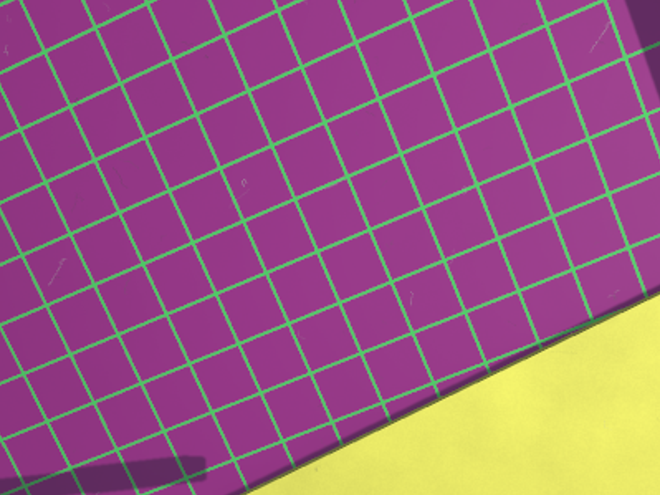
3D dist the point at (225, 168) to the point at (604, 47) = 12 centimeters
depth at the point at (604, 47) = 16 centimeters
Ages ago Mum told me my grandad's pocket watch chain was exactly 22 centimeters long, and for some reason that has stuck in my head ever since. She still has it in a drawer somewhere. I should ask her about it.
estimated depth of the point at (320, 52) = 16 centimeters
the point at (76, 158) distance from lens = 18 centimeters
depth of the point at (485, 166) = 16 centimeters
